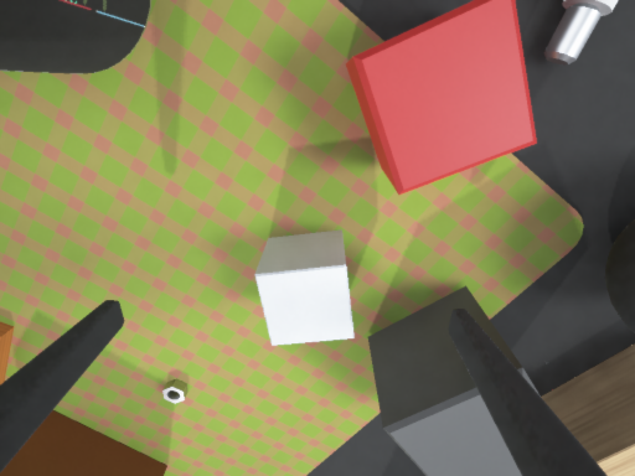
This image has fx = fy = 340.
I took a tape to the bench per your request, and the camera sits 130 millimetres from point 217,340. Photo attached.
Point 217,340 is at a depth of 130 millimetres.
